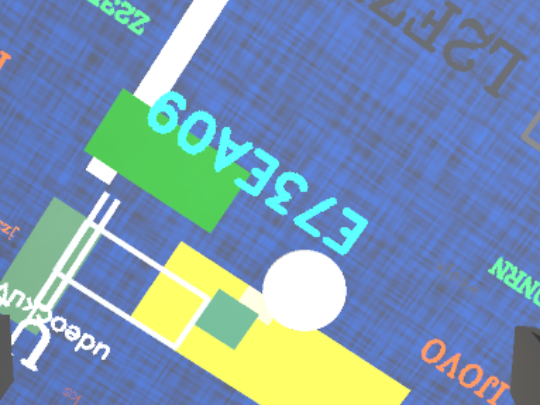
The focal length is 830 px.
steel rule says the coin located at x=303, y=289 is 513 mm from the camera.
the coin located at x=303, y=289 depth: 513 mm
